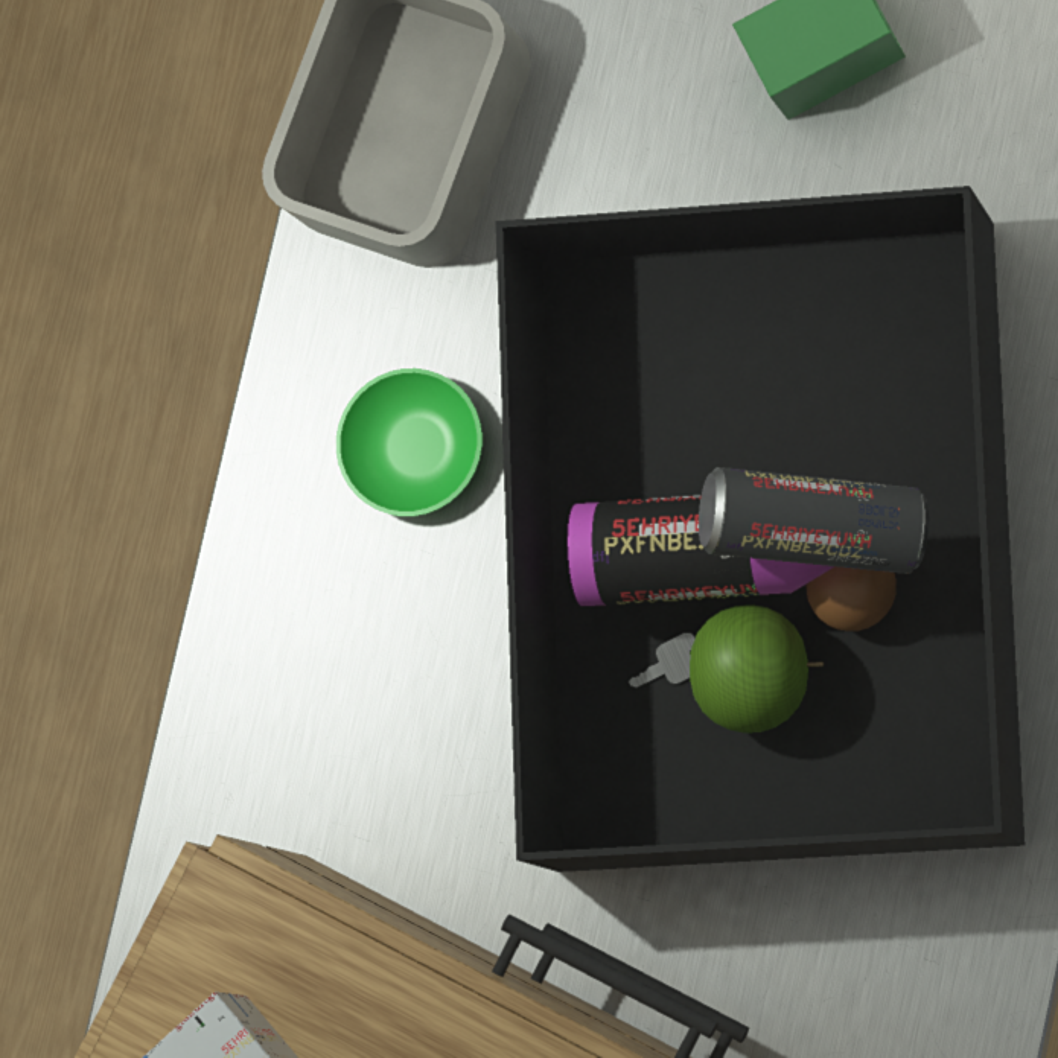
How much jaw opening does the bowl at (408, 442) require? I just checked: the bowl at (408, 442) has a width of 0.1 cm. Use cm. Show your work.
0.1 cm can't be right, so I'll go by the picture.
Depth ~ 310.4 cm
Endpoints: (335, 442), (480, 442)
Size in pixels = 480 - 335 = 145 px
Focal length ~ 4800 px
Actual size = depth * size in pixels / focal length = 310.4 * 145 / 4800 = 9.4 cm
